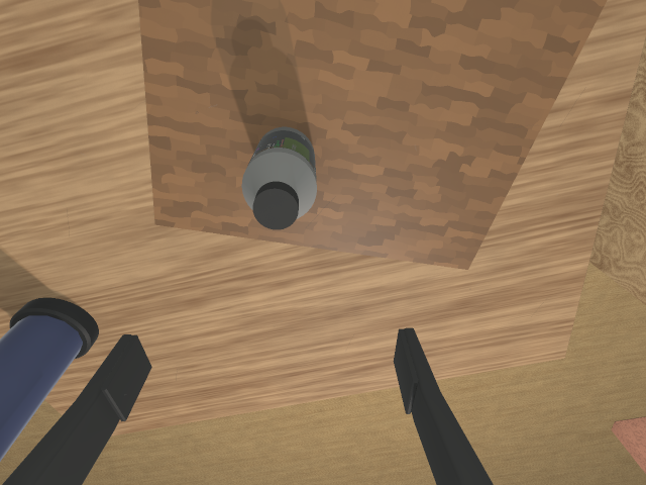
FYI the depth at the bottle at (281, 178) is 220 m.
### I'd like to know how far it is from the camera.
That 220 m doesn't fit this picture. I'd estimate 223 mm.

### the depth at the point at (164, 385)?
488 mm

